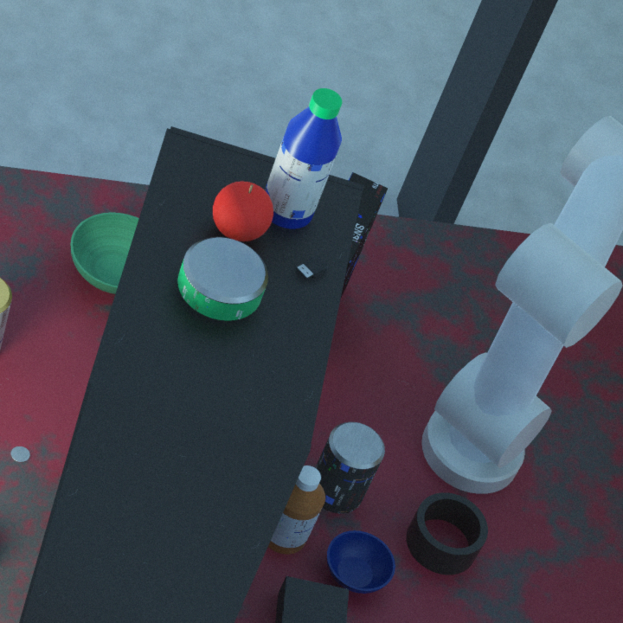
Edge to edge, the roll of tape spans 0.09 metres.
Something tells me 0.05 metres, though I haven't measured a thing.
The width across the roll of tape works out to 0.09 metres.
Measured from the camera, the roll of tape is 2.62 metres away.
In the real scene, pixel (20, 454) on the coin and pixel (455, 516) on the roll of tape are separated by 0.58 metres, point to point.
